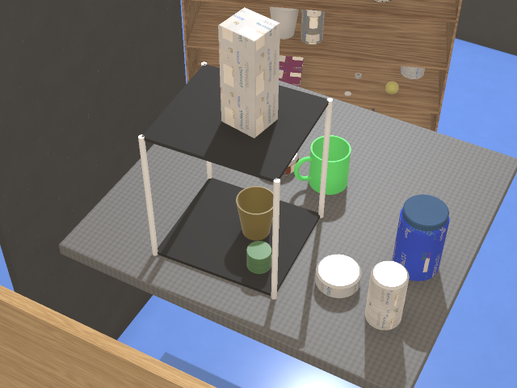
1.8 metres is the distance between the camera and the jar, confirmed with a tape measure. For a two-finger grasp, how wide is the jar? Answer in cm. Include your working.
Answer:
Distance from the camera = 180.0 cm, as given
Opposite edges: (397, 233), (445, 242)
Span in pixels = sqrt((445 - 397)^2 + (242 - 233)^2) = 49 px
Focal length ≈ 870 px
Physical span = distance from the camera * span in pixels / focal length = 180.0 * 49 / 870 = 10.1 cm
